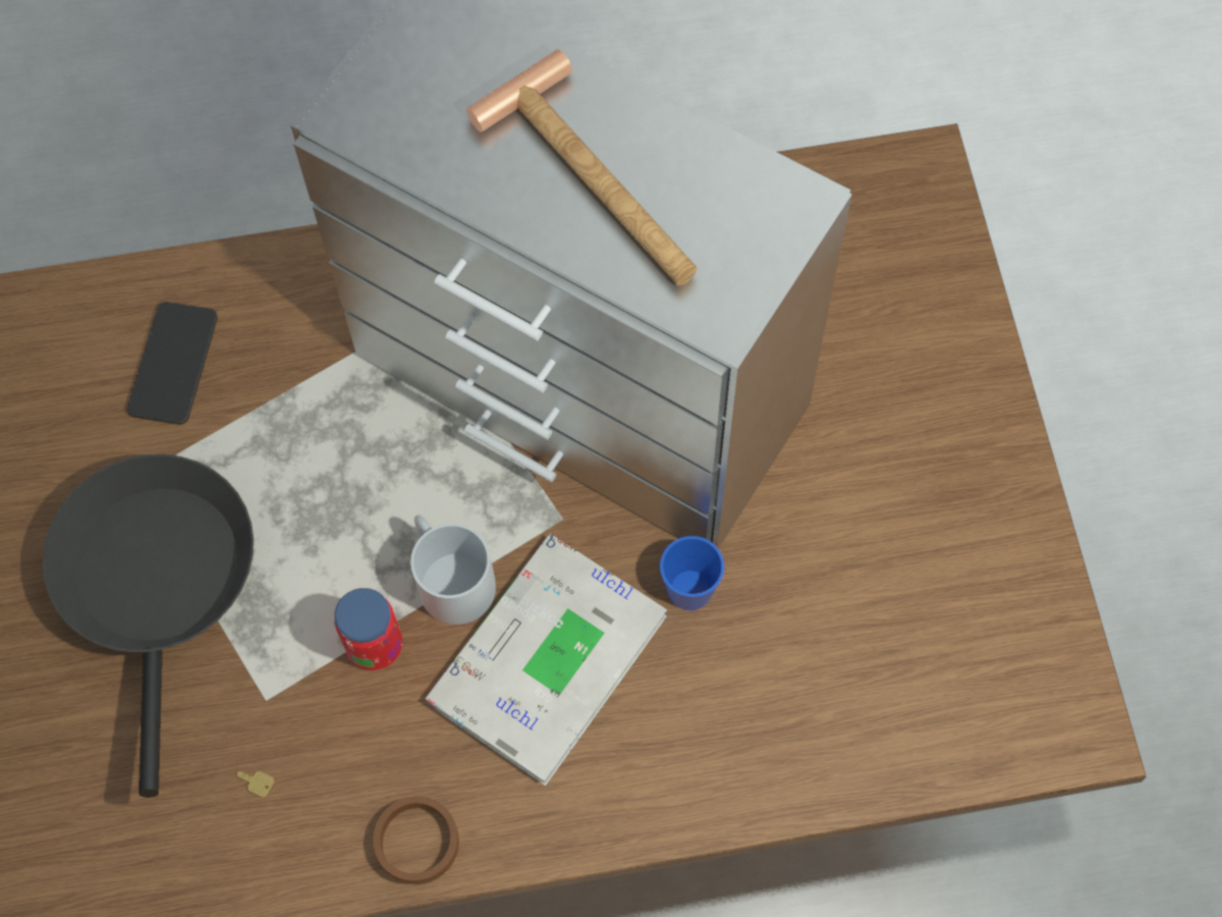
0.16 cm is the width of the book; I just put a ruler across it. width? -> Roughly 0.16 metres. The 0.16 cm figure must have the wrong number or unit.
